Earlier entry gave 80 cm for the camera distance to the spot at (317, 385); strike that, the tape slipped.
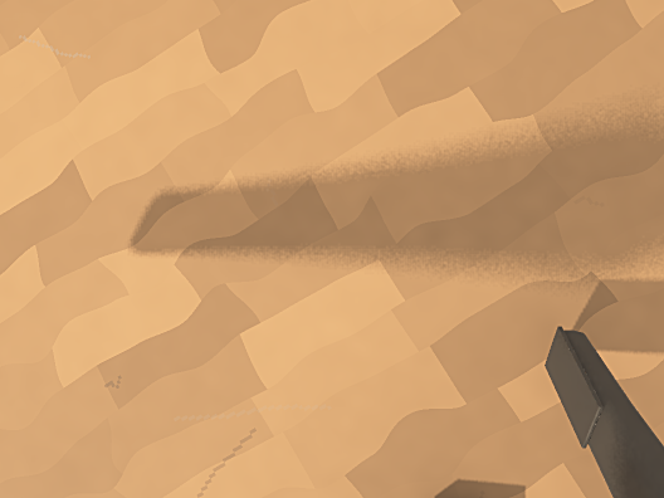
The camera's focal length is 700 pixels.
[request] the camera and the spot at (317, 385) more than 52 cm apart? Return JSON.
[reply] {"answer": false}
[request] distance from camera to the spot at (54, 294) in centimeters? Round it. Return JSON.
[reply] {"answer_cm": 14}
